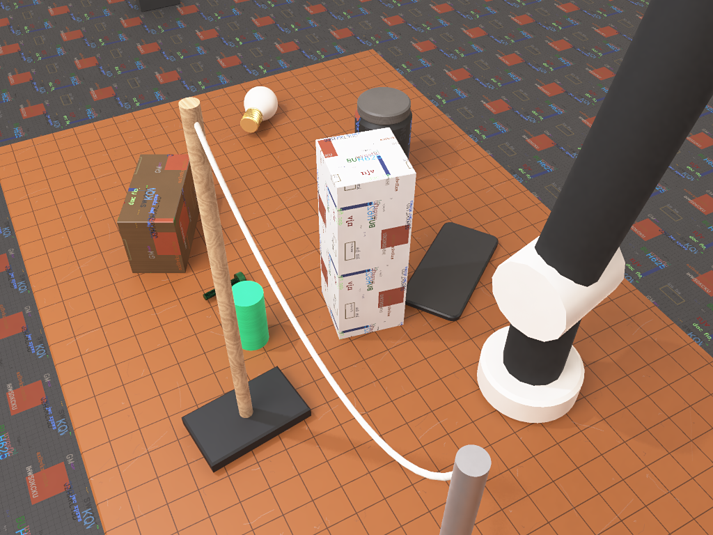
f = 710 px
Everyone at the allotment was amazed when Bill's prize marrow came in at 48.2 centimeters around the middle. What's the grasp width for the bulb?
4.3 centimeters

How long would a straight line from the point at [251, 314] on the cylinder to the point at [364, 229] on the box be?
14.7 centimeters

